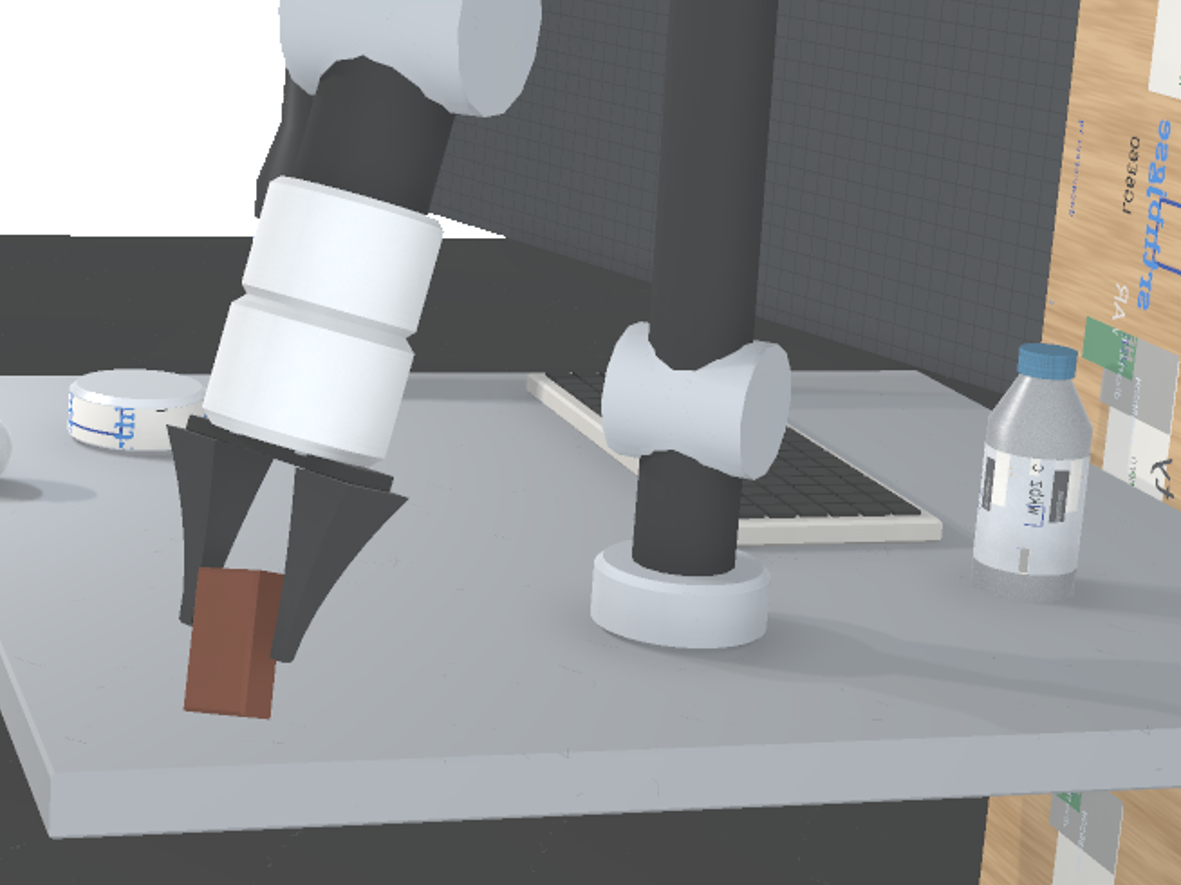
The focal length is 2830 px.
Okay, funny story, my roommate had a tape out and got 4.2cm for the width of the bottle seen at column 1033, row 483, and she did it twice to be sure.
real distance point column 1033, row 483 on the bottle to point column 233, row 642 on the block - 48.5cm.
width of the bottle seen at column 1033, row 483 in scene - 4.2cm.
